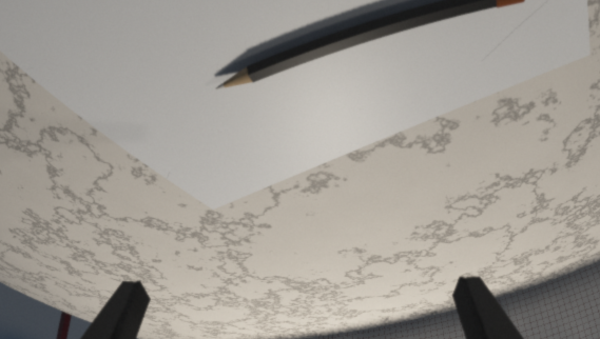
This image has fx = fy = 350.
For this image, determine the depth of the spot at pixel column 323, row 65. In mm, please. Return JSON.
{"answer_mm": 146}
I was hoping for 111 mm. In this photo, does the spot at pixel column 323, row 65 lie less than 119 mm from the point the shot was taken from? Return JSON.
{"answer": false}
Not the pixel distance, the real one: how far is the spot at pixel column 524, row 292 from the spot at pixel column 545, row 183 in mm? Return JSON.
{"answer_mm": 336}
